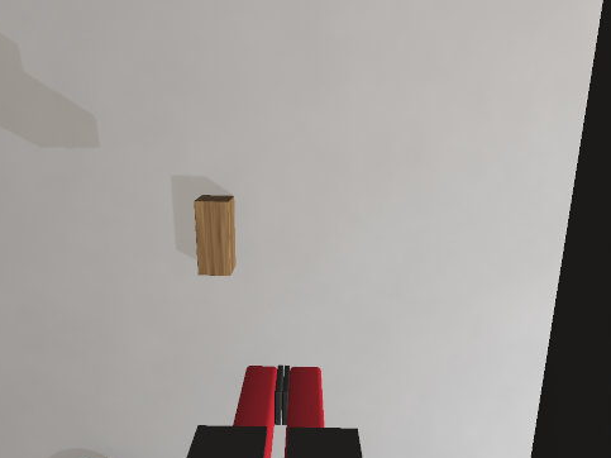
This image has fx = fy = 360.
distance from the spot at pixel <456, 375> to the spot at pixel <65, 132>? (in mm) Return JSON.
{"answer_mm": 377}
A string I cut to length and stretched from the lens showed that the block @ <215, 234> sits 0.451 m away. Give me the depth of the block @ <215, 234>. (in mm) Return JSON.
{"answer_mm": 451}
